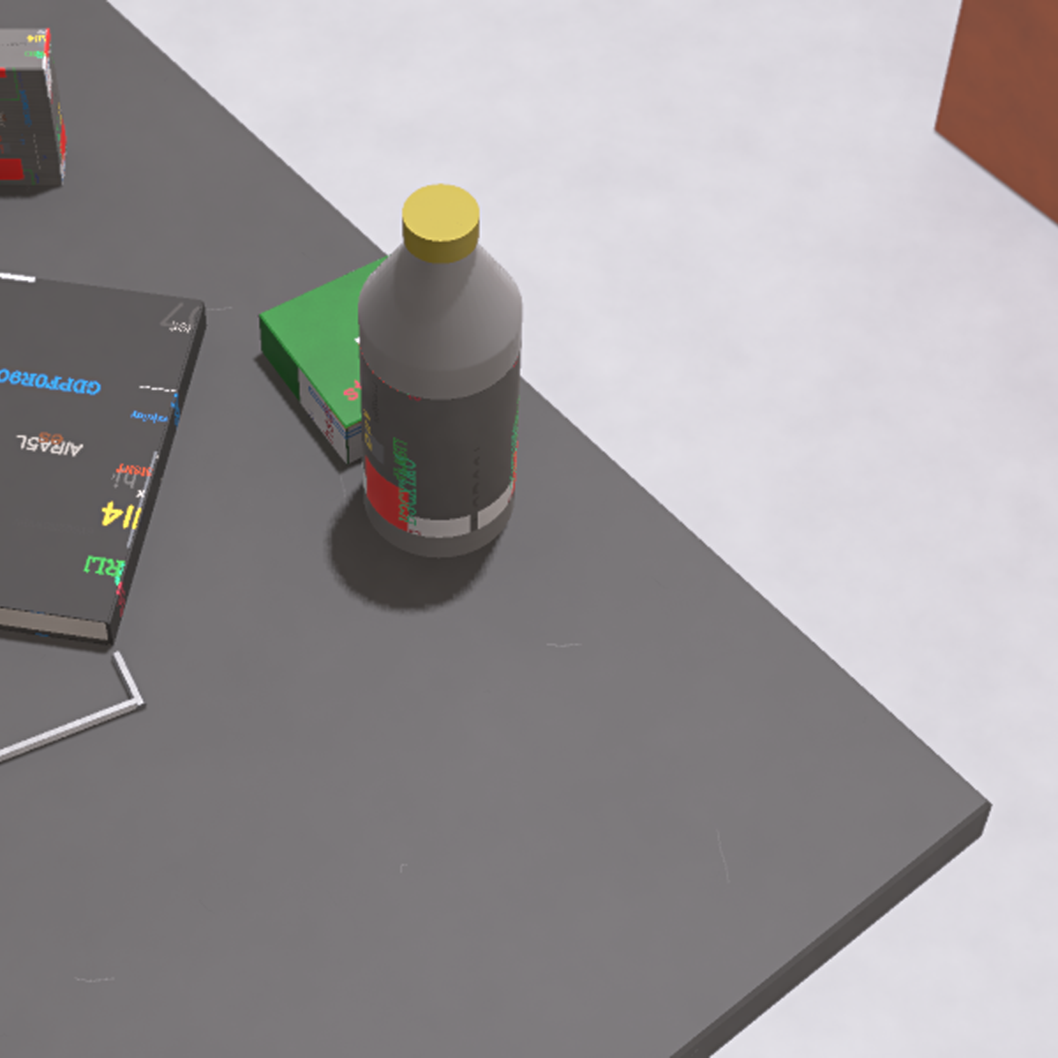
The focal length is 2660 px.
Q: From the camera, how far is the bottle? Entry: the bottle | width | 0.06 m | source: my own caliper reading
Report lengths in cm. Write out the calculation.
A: Actual size ~ 6.0 cm (from the question)
Edges: (360, 370), (519, 370)
Size in pixels = 519 - 360 = 159 px
Depth = focal length * actual size / size in pixels = 2660 * 6.0 / 159 = 100.4 cm
